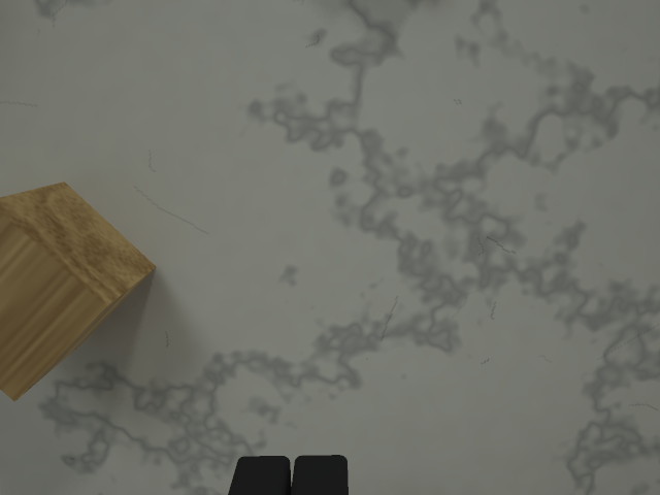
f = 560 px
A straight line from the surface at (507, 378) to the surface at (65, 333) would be 11.9 cm long.
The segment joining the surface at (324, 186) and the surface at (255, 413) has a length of 7.2 cm.
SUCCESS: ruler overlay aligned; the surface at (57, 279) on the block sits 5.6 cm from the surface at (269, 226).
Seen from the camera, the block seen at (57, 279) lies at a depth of 12.7 cm.
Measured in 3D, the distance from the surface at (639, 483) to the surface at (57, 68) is 20.8 cm.
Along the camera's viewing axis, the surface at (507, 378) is 16.6 cm out.
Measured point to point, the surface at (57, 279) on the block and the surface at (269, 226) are 5.6 cm apart.
